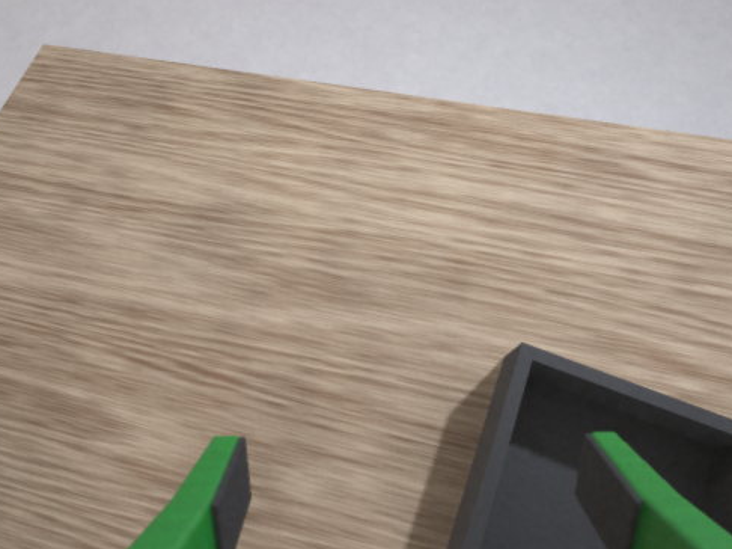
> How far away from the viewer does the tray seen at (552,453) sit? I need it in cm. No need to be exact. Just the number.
16
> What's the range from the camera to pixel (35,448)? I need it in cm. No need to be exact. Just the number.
17
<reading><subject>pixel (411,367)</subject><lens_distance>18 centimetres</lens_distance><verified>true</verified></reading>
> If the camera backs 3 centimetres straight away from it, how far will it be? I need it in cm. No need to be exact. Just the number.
21
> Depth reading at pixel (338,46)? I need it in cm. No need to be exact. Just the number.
137
